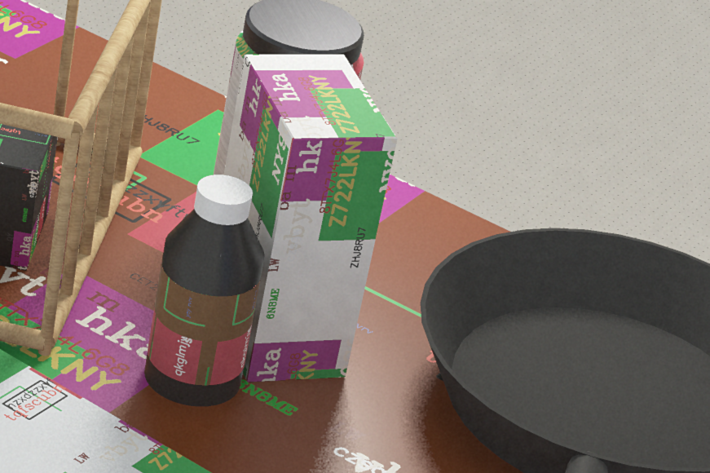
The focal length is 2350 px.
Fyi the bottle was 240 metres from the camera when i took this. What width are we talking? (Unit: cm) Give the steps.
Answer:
240 metres can't be right, so I'll go by the picture.
Distance from the camera ≈ 128.7 cm
Edges: (158, 281), (256, 299)
Size in the image = √((256 − 158)² + (299 − 281)²) = 100 px
Real size = distance from the camera × size in the image ÷ focal length = 128.7 × 100 ÷ 2350 = 5.5 cm
